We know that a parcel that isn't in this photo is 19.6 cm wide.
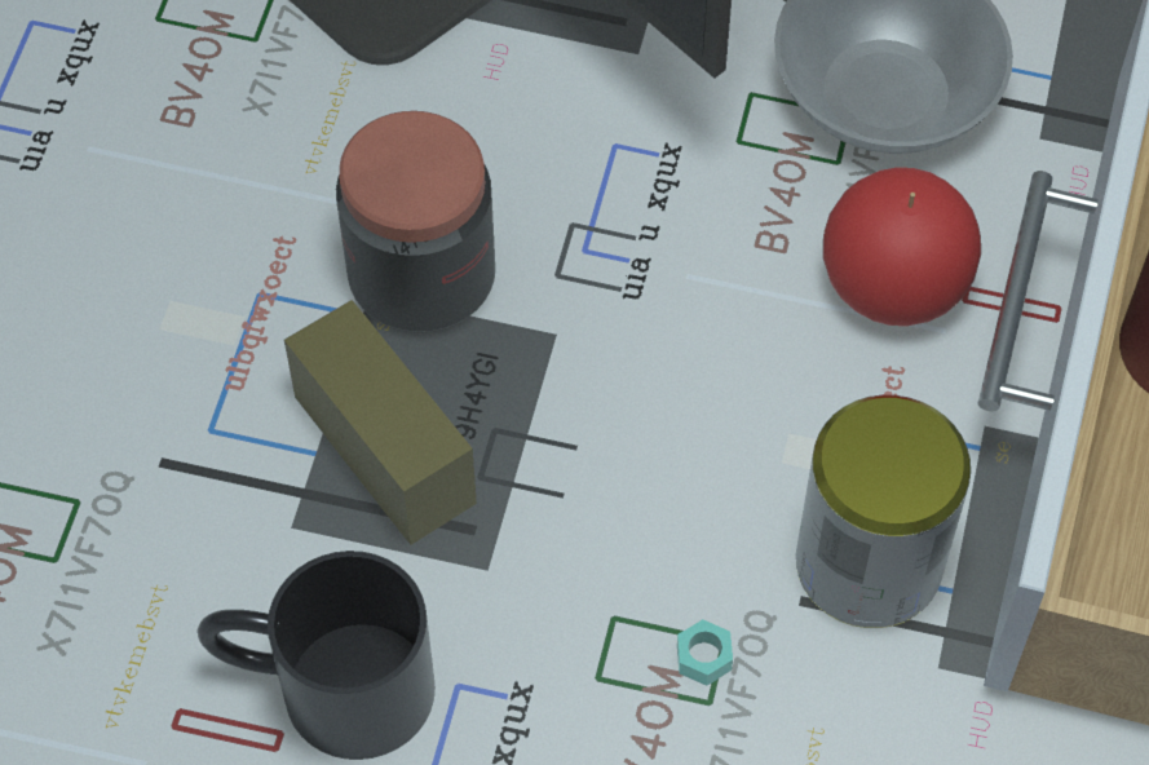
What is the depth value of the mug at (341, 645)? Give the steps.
Actual size ≈ 9.7 cm
Endpoints: (279, 586), (426, 720)
Size in pixels = √((426 - 279)² + (720 - 586)²) = 199 px
Focal length ≈ 2560 px
Depth = focal length · actual size / size in pixels = 2560 · 9.7 / 199 = 124.8 cm
